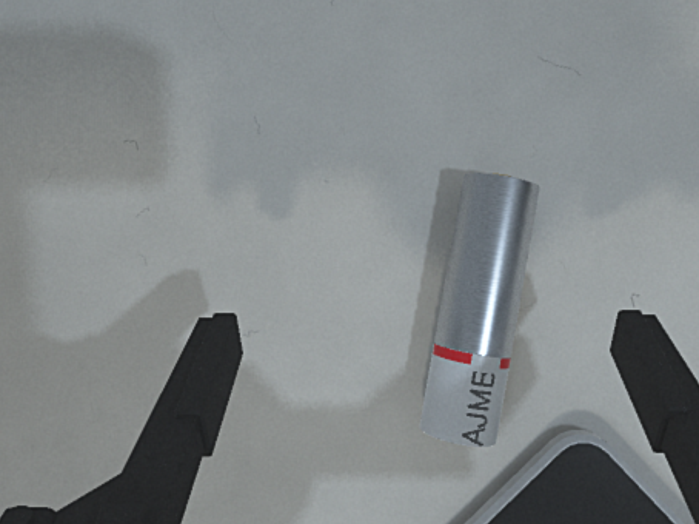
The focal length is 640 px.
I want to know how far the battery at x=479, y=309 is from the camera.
16.2 cm, roughly.

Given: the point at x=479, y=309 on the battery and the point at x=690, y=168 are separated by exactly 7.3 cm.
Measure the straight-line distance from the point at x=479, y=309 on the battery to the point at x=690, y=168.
7.3 cm

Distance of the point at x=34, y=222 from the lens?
The camera is 18.3 cm from the point at x=34, y=222.

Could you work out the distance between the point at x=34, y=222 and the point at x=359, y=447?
I get 10.8 cm.

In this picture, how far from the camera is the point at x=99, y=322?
18.1 cm.

